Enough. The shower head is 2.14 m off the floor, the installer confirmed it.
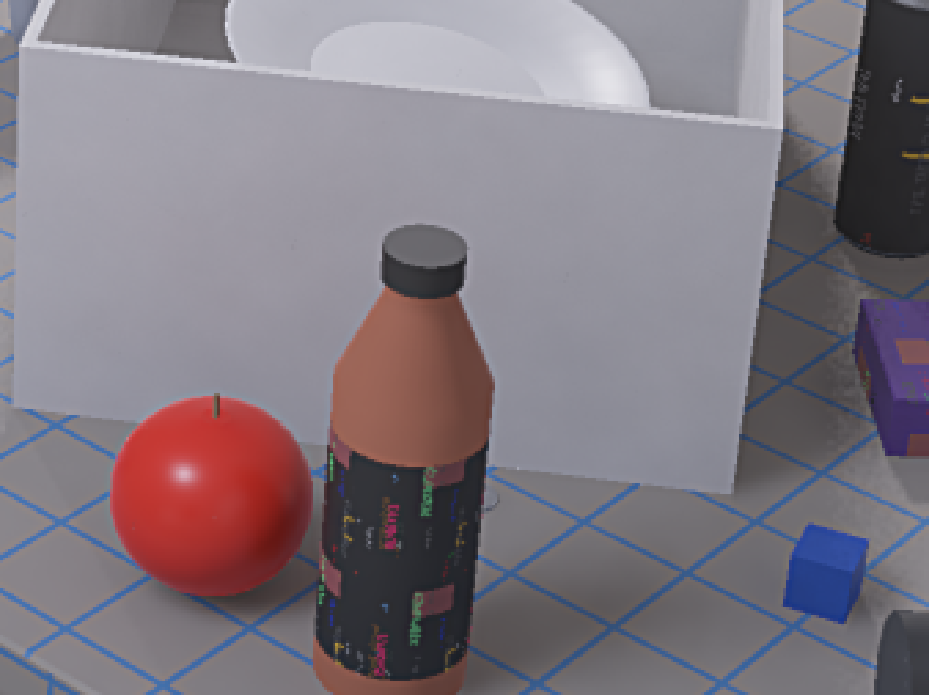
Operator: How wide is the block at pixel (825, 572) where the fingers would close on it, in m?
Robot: About 0.03 m.
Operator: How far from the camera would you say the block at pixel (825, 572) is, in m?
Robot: About 1.3 m.
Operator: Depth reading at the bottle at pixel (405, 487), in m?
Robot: About 1.2 m.
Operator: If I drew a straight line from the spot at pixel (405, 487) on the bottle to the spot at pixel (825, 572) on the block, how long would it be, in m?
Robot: About 0.2 m.
